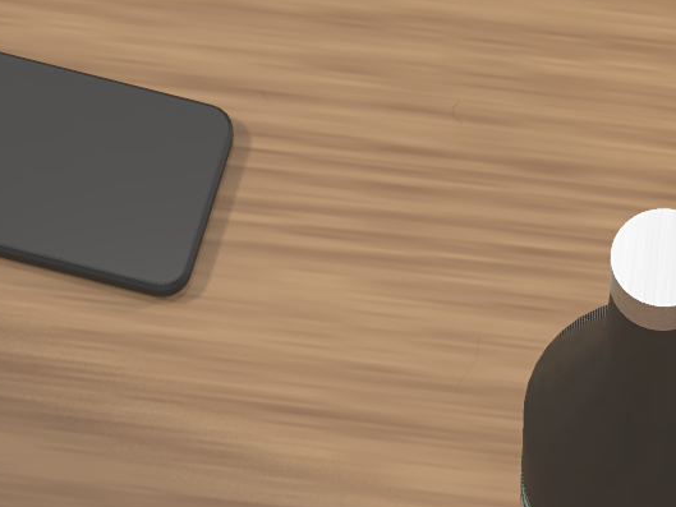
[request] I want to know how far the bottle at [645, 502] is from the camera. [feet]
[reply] about 7.3 ft
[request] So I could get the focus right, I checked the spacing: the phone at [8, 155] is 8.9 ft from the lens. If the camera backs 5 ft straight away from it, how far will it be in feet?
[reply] 13.9 ft
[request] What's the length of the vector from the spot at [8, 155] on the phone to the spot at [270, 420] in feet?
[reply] about 0.4 ft
